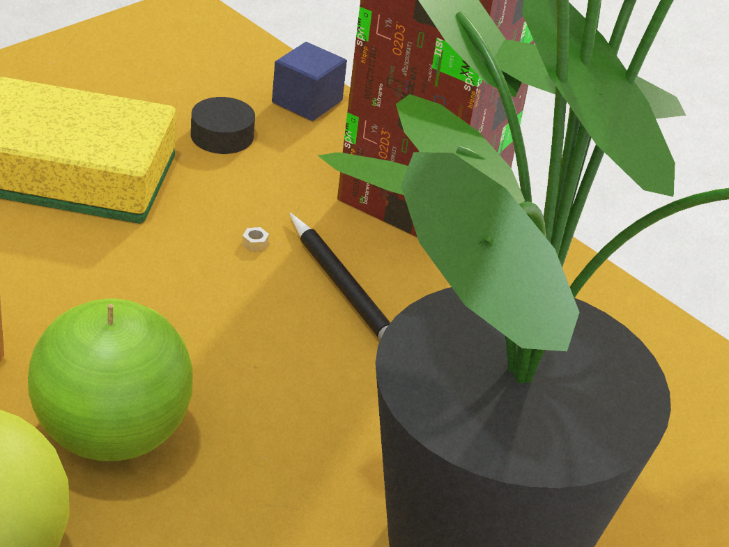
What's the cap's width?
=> Around 3.7 centimetres
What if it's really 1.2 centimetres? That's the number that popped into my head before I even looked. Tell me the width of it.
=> Around 3.7 centimetres
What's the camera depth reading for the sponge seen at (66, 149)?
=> Around 81.4 centimetres
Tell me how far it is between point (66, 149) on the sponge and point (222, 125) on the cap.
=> Around 10.7 centimetres
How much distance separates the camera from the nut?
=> Around 82 centimetres
